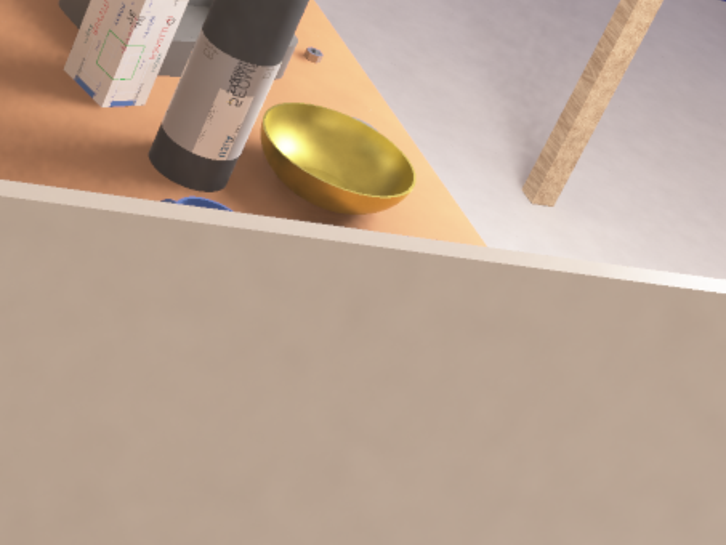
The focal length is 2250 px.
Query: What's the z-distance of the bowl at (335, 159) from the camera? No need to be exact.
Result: 247 cm.
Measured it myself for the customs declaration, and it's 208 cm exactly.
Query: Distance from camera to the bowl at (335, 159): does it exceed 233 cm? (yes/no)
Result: No.
